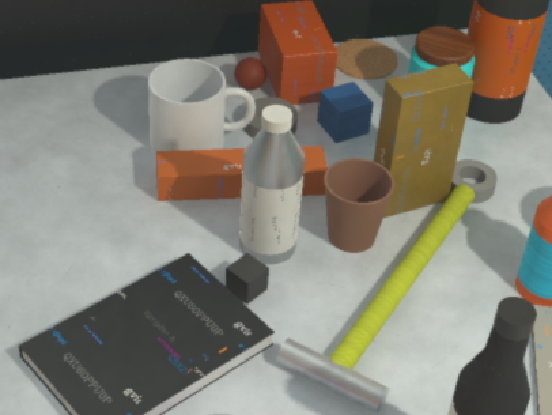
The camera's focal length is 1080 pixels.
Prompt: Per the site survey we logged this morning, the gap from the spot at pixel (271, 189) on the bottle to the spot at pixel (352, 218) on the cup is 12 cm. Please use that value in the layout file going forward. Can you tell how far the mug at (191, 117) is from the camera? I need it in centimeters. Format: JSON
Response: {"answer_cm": 144.2}

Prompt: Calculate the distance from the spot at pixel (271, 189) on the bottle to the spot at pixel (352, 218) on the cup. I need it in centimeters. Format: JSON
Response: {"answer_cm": 12}

